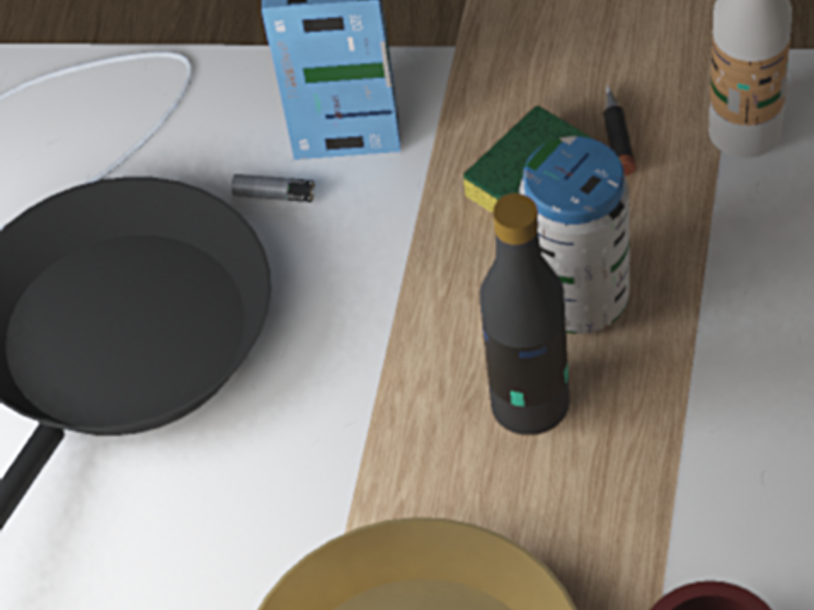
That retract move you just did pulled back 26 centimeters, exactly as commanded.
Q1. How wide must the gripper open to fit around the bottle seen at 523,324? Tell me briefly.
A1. The bottle seen at 523,324: about 6 centimeters.

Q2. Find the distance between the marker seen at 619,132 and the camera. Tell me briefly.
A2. The marker seen at 619,132 sits about 170 centimeters away.

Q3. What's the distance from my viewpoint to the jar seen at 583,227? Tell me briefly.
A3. 150 centimeters from the camera.

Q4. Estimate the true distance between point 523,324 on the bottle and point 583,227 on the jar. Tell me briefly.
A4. I get 10 centimeters.

